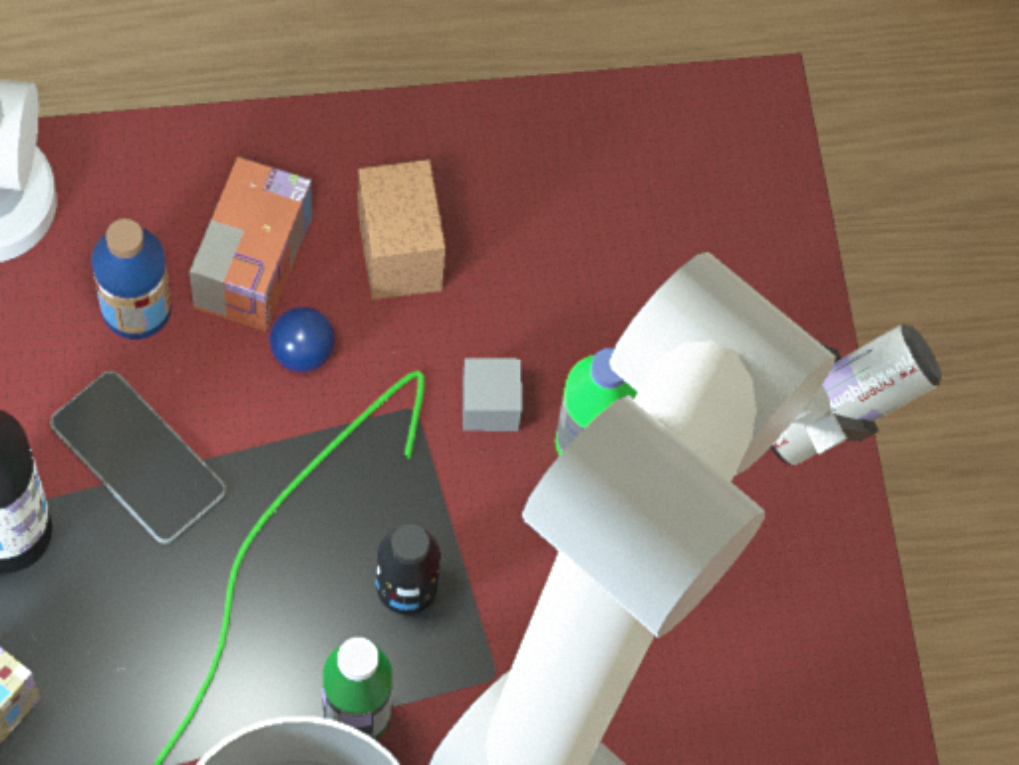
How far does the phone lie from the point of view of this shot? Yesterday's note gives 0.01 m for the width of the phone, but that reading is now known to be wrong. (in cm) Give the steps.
Physical size ~ 7.1 cm
Edge pixels: (107, 485), (168, 428)
Apparent size = sqrt((168 - 107)**2 + (485 - 428)**2) = 83 px
Focal length ~ 2660 px
Depth = focal length * physical size / apparent size = 2660 * 7.1 / 83 = 227.5 cm
